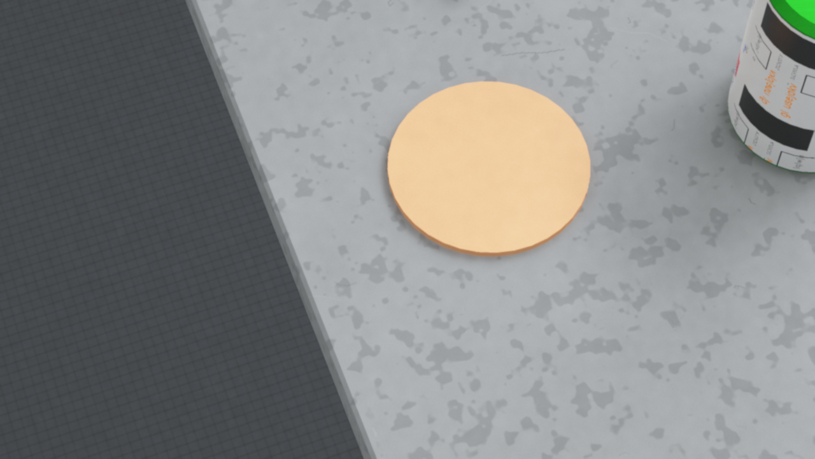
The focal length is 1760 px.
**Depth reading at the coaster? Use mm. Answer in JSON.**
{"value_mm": 854}

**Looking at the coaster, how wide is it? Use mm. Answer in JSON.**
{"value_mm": 98}

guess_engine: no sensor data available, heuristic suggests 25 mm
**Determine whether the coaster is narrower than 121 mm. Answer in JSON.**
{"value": true}

